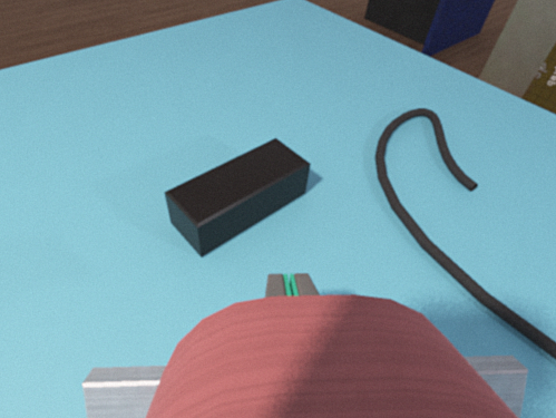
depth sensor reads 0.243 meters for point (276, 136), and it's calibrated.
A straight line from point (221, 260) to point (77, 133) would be 0.133 meters long.
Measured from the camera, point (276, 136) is 0.243 meters away.
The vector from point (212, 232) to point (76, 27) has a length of 2.385 meters.
